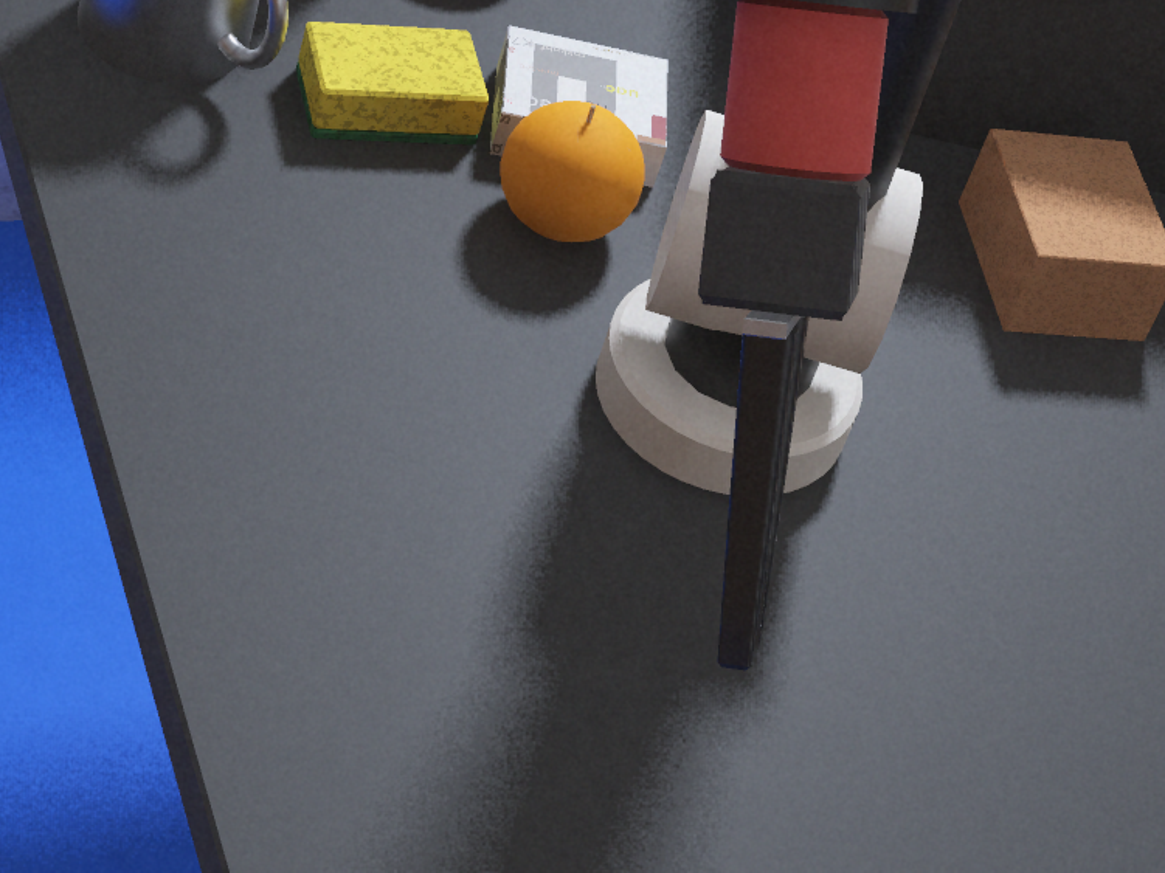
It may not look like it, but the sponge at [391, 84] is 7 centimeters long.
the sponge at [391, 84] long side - 7 centimeters
